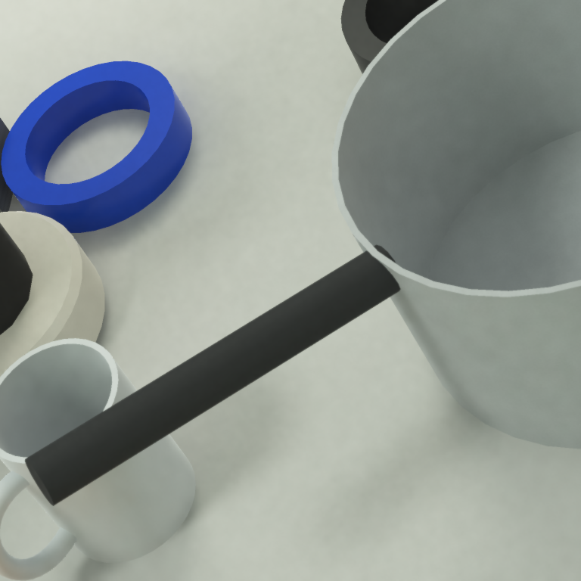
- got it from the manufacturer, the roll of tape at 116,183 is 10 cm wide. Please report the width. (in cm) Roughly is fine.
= 10
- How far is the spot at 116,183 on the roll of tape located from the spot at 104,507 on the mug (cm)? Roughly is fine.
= 22
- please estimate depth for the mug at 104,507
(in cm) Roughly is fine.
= 86
